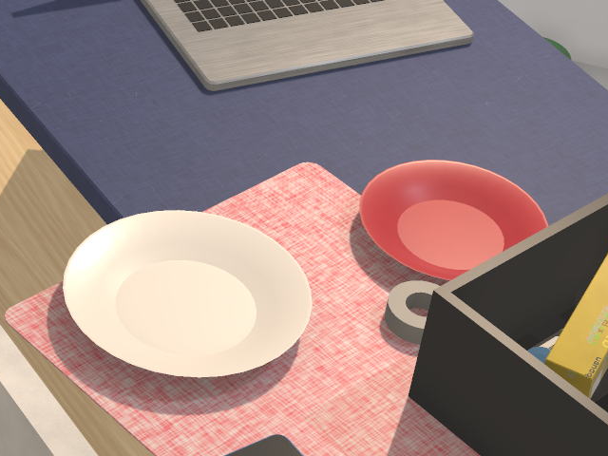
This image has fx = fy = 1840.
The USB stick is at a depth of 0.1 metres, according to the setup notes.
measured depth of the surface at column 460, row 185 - 1.8 metres
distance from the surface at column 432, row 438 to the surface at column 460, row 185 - 0.3 metres
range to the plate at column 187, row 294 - 1.6 metres
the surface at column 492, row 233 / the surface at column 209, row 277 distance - 0.3 metres
